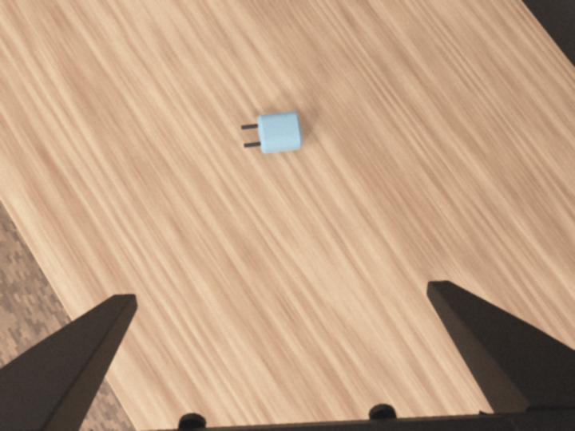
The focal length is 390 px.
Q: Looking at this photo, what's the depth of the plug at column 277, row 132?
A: About 37.7 centimeters.
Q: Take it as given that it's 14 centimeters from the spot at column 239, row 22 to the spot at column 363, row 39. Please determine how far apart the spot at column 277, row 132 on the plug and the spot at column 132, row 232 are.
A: About 17.3 centimeters.
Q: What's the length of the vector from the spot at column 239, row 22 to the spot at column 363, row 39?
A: 14 centimeters.
